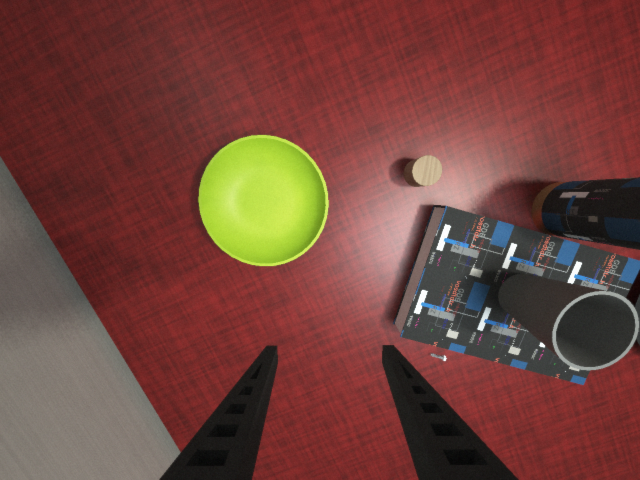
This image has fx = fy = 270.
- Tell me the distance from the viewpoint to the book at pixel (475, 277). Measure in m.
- About 0.309 m
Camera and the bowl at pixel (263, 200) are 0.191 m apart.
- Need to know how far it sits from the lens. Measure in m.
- 0.191 m
